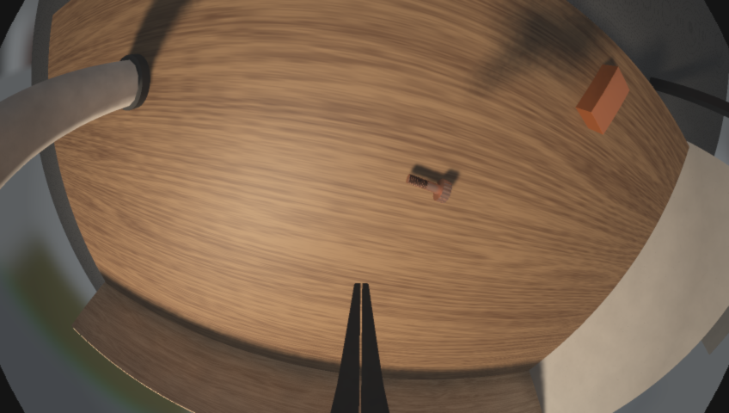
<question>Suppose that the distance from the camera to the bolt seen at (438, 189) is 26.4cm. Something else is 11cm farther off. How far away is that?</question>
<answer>37.4cm.</answer>
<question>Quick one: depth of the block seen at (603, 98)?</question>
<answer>17.6cm.</answer>
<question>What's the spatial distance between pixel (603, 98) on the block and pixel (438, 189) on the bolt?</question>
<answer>24.8cm.</answer>
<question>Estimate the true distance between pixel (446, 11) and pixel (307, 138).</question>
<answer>20.4cm.</answer>
